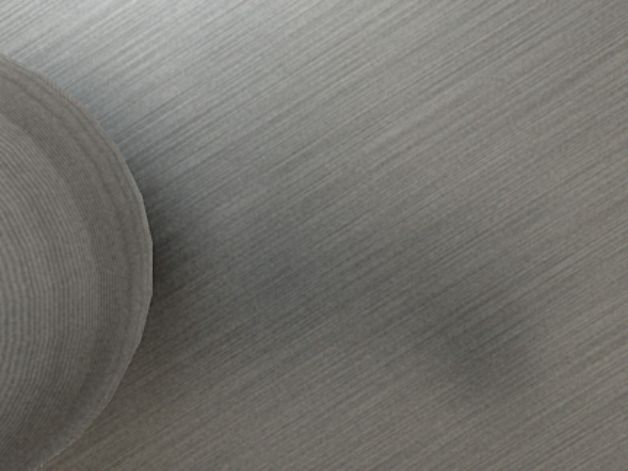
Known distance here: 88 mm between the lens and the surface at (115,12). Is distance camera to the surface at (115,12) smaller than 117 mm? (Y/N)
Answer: Y
